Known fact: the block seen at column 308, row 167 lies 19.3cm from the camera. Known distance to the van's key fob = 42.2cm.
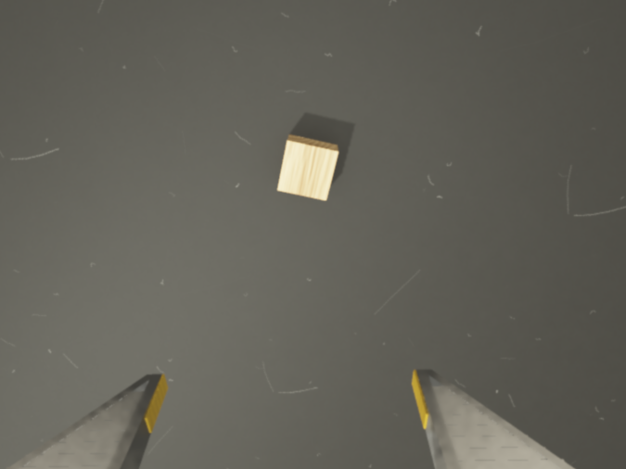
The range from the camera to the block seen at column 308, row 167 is 19.3cm.
